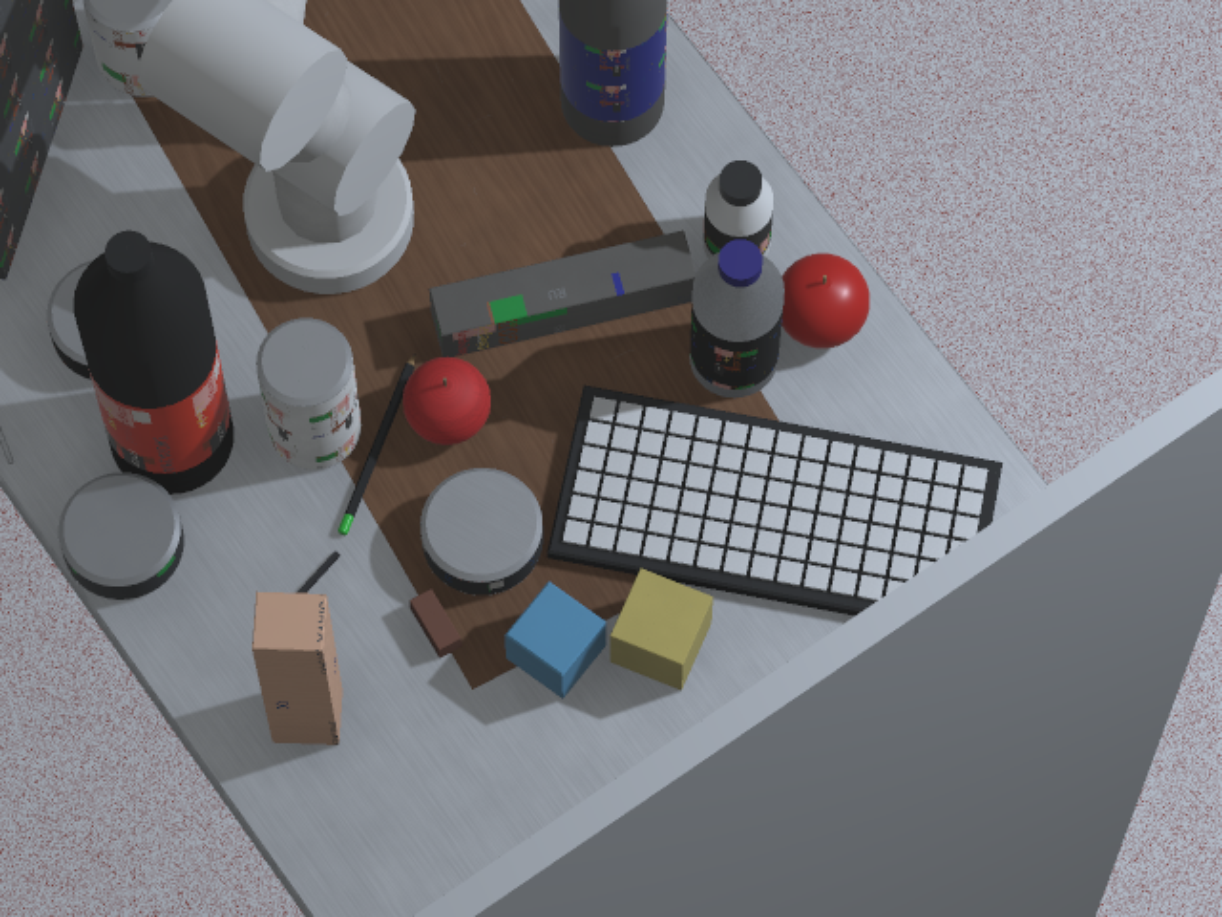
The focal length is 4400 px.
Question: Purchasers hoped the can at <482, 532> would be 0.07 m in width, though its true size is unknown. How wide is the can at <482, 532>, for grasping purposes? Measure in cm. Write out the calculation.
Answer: Distance ~ 305.1 cm
Opposite edges: (421, 532), (541, 532)
Size in pixels = 541 - 421 = 120 px
Actual size = distance * size in pixels / focal length = 305.1 * 120 / 4400 = 8.3 cm
